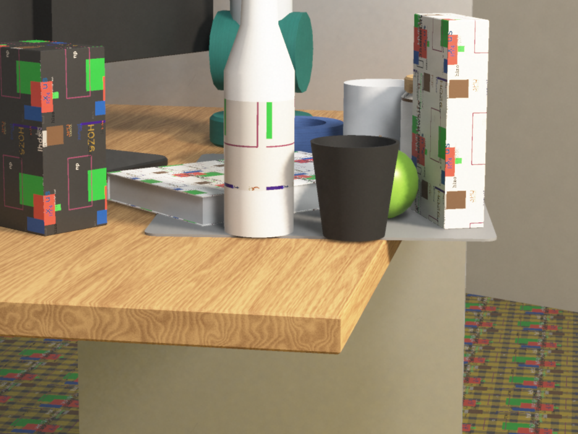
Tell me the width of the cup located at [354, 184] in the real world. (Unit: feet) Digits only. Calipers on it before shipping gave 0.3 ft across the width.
0.3
